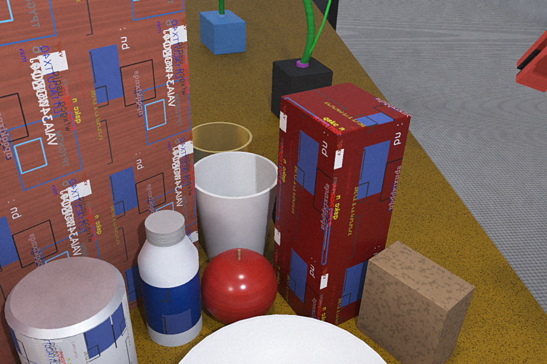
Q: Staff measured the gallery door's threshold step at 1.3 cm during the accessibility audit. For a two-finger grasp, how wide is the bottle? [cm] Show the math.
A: Depth: about 40.5 cm
Edges: (140, 280), (199, 275)
Size in pixels = sqrt((199 - 140)^2 + (280 - 275)^2) = 59 px
Focal length: about 510 px
Actual size = depth * size in pixels / focal length = 40.5 * 59 / 510 = 4.7 cm
